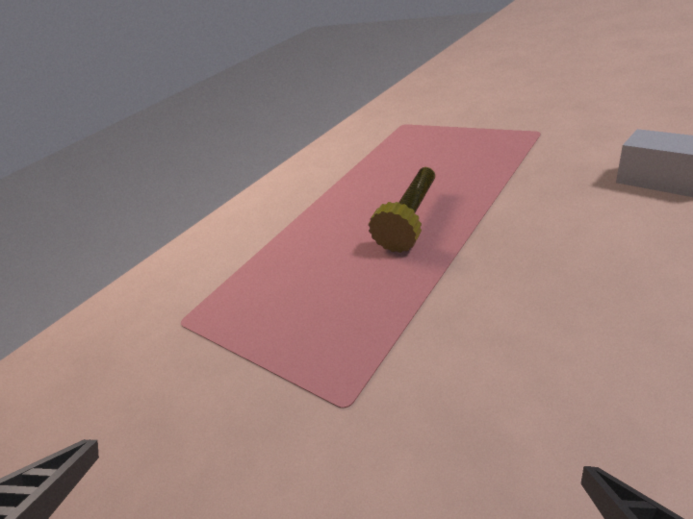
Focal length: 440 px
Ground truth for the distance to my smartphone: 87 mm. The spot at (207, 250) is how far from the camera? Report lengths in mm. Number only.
506
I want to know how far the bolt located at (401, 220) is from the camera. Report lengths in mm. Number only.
395
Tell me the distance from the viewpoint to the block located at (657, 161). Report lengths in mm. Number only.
397
